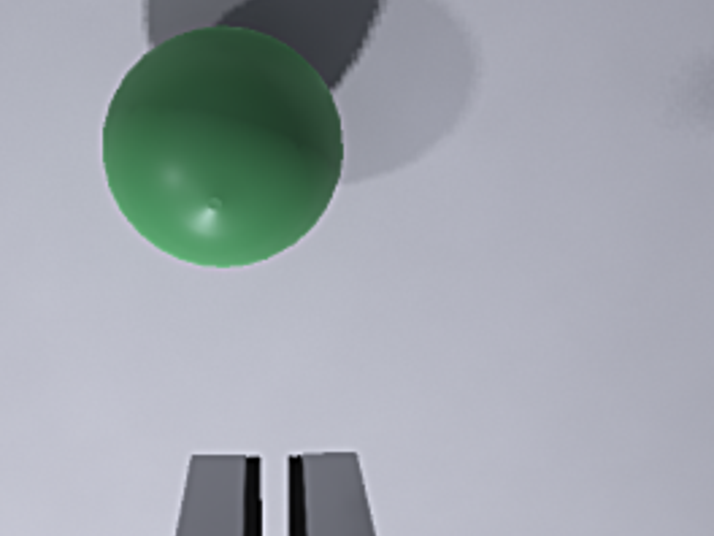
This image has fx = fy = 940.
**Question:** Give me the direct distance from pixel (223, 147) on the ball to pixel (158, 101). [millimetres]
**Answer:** about 13 millimetres

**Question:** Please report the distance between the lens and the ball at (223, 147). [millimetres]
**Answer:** about 144 millimetres

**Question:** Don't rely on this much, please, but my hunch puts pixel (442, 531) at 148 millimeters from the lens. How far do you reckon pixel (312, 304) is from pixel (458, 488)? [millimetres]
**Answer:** about 66 millimetres

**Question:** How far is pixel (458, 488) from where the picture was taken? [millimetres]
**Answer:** about 242 millimetres

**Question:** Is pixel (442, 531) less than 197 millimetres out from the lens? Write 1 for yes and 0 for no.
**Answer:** 0

